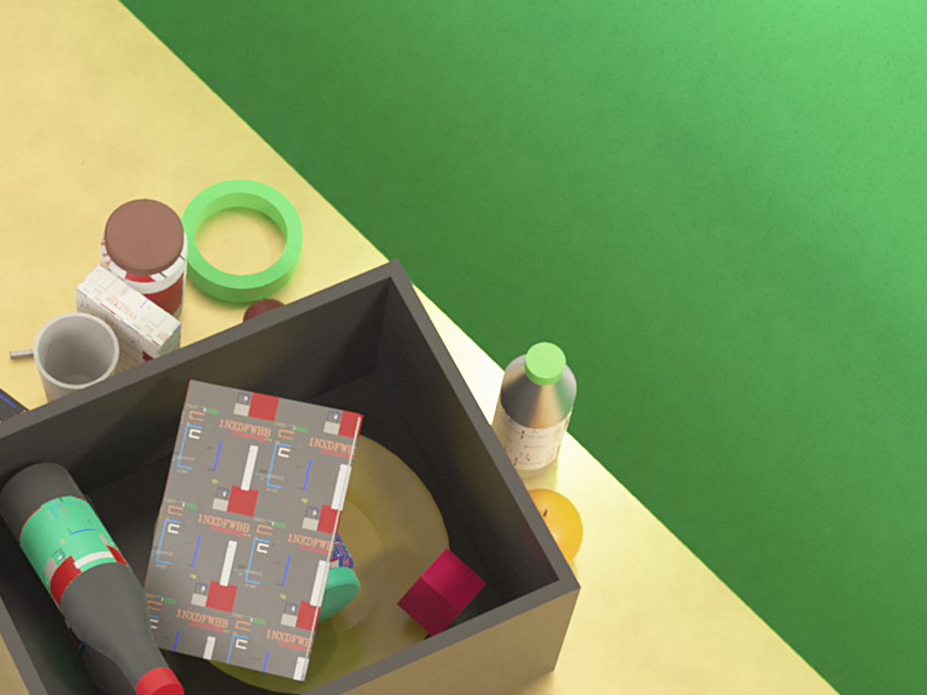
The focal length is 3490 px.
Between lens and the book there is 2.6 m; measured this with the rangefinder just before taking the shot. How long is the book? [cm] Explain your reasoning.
Depth ≈ 260.0 cm (as stated)
Endpoints: (218, 660), (276, 397)
Span in pixels = √((276 − 218)² + (660 − 397)²) = 269 px
Real span = depth × span in pixels ÷ focal length = 260.0 × 269 ÷ 3490 = 20.0 cm
